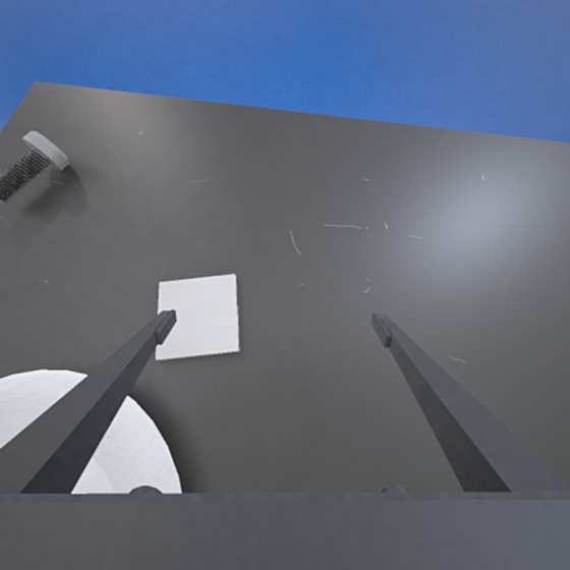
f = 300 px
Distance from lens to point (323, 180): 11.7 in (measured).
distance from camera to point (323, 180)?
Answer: 11.7 in
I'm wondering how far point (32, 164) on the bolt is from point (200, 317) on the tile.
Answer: 9.1 in
